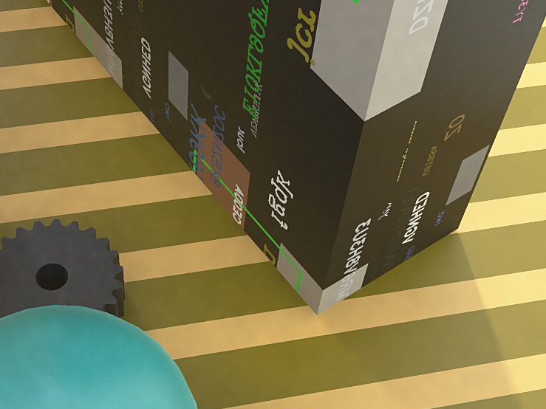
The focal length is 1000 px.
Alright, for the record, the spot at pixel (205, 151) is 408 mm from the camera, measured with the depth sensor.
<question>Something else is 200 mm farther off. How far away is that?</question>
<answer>608 mm</answer>
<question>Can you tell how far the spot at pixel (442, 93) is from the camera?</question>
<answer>320 mm</answer>
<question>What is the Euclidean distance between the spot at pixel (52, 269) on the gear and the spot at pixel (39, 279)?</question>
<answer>6 mm</answer>
